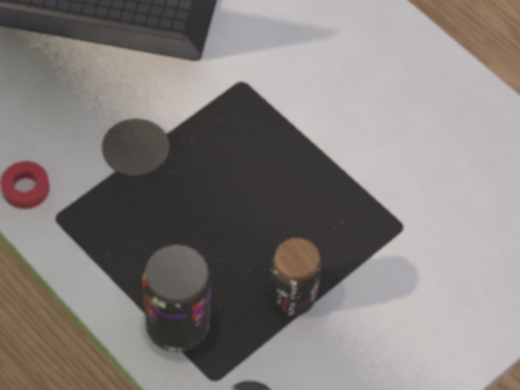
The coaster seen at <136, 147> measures 0.09m across.
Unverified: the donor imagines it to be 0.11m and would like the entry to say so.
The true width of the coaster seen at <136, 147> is 0.09m.
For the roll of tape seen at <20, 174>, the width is 0.06m.
